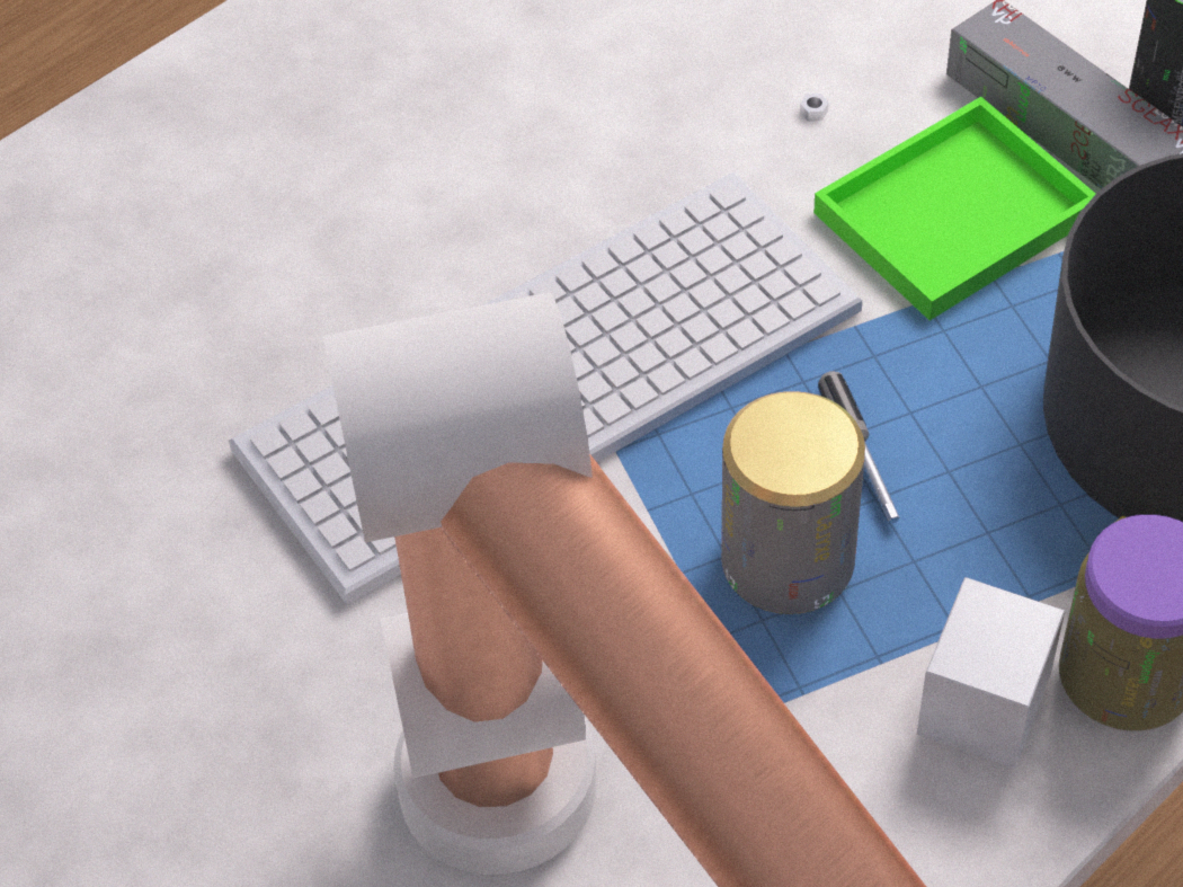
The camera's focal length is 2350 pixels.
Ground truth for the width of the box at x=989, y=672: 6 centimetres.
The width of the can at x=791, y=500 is 7 centimetres.
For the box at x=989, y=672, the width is 6 centimetres.
